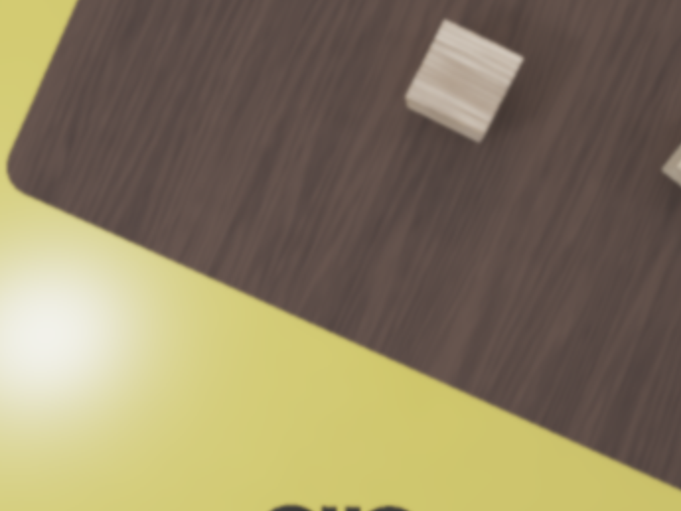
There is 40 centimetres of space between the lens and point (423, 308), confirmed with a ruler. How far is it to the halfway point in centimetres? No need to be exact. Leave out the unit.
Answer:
20
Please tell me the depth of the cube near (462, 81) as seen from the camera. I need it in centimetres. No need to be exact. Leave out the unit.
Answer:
36
